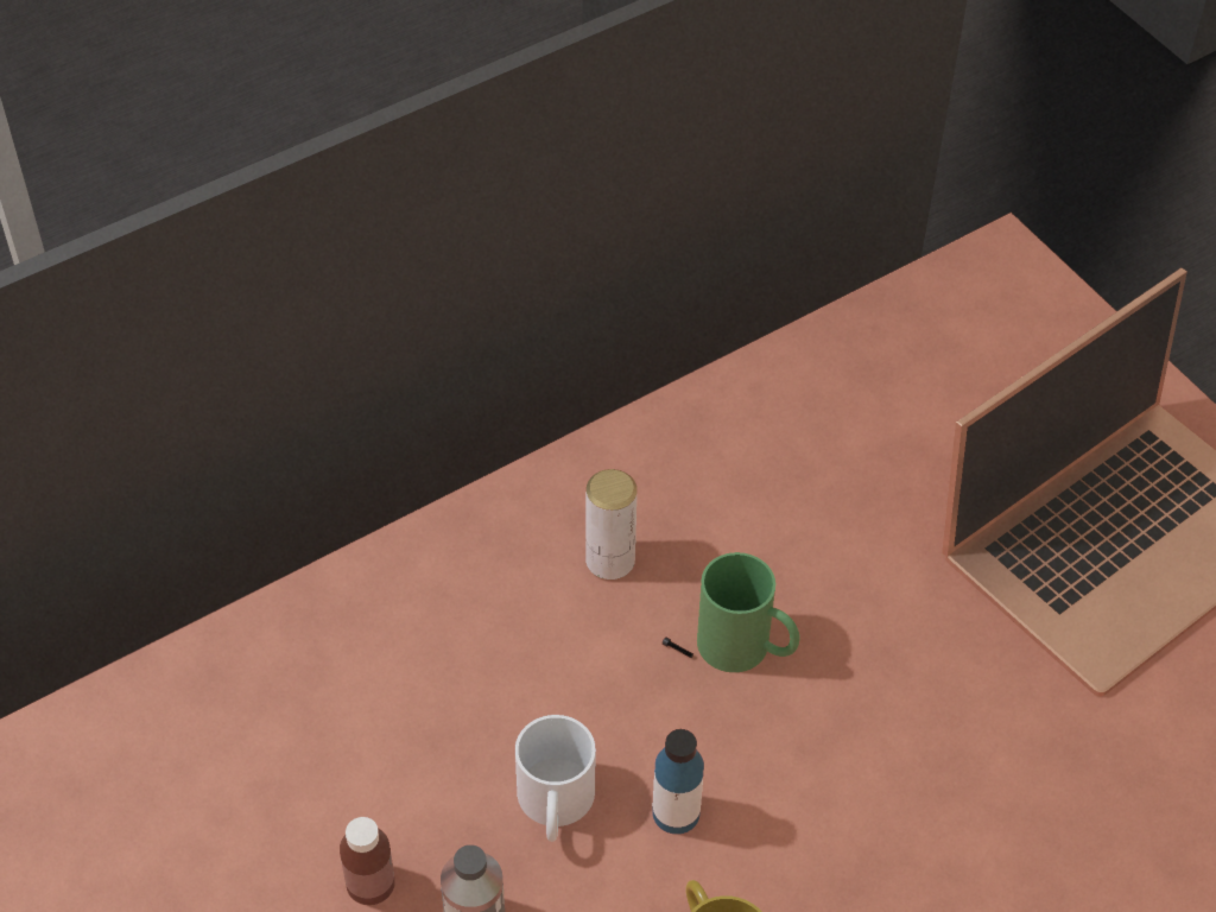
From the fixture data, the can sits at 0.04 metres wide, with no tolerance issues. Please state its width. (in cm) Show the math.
Physical span: about 4.0 cm, as given
So the width is 4.0 cm.
